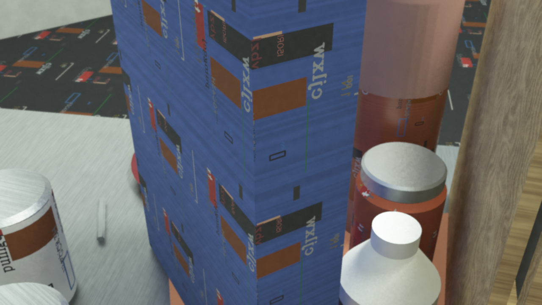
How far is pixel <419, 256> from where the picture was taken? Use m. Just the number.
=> 0.36
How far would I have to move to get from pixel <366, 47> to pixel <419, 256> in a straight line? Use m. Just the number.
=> 0.17
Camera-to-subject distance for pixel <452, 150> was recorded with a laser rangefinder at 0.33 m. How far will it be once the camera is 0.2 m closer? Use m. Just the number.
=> 0.13
